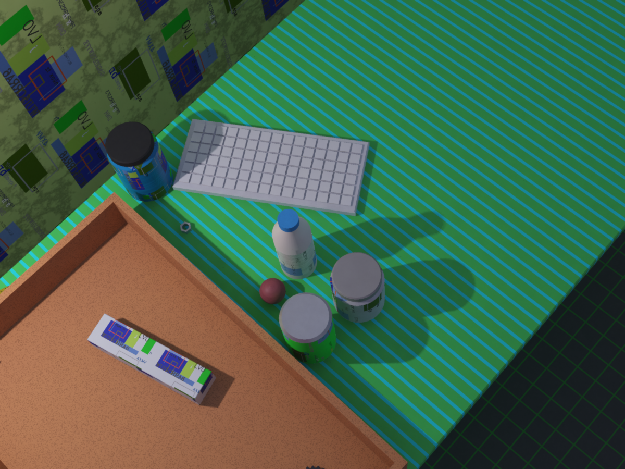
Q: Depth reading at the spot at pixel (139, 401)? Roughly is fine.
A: About 1.3 m
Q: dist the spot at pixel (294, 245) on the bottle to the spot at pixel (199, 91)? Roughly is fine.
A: About 1 m
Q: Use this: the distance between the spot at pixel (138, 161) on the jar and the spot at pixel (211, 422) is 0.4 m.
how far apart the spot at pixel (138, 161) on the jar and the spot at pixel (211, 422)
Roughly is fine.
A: 0.4 m
